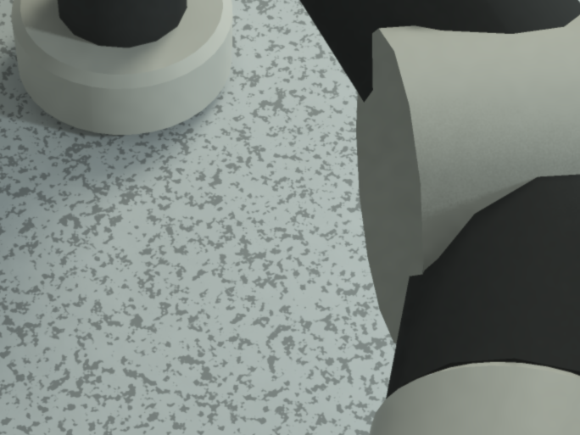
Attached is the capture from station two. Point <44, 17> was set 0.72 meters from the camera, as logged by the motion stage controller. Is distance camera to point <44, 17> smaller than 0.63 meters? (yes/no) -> No
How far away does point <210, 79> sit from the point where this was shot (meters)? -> About 0.73 meters
